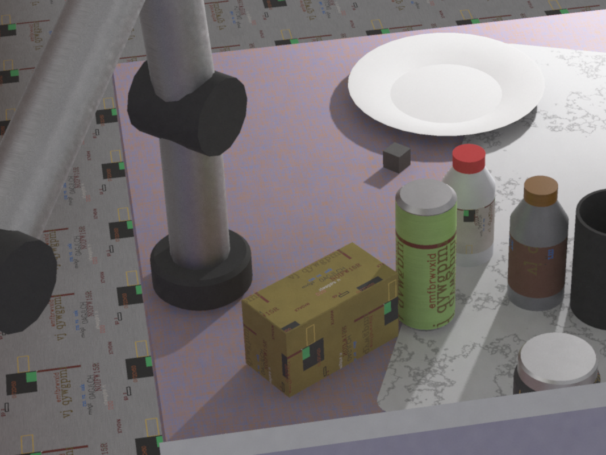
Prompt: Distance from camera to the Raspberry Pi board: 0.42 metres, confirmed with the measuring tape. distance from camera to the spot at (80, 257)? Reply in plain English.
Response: Looks like 3.28 metres.

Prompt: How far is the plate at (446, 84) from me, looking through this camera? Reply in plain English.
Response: About 1.93 metres from the camera.

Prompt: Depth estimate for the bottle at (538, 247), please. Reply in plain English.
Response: Depth: 1.57 metres.

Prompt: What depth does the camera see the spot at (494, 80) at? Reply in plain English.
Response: 1.93 metres, roughly.

